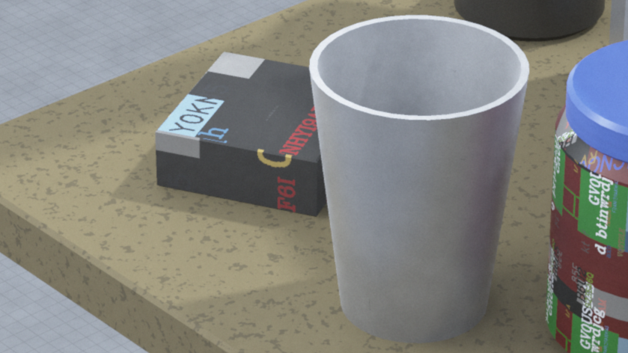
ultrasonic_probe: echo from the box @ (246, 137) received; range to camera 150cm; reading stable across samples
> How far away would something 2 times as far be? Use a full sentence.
That comes to 300cm.
